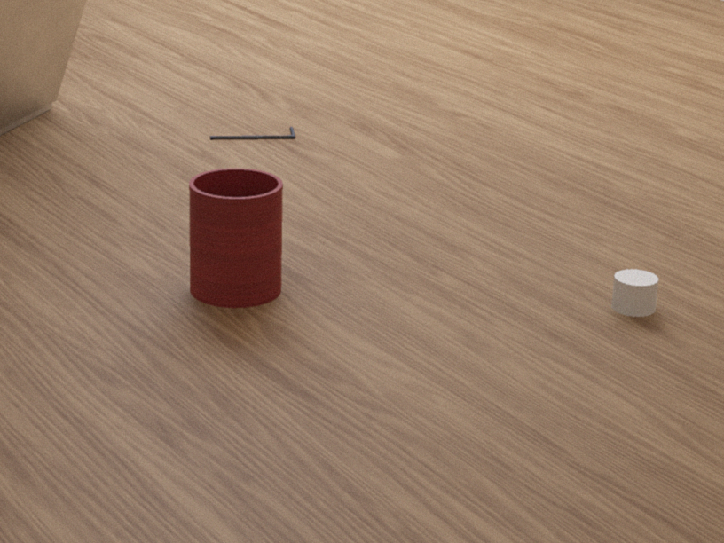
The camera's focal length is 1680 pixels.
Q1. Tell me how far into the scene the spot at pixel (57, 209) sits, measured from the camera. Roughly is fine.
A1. approximately 133 cm

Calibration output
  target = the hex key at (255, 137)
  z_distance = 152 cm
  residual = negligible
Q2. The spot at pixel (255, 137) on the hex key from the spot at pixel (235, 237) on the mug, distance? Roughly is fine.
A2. approximately 39 cm

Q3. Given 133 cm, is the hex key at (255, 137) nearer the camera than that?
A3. no

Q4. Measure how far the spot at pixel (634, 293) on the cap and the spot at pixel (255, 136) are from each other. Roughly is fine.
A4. approximately 48 cm

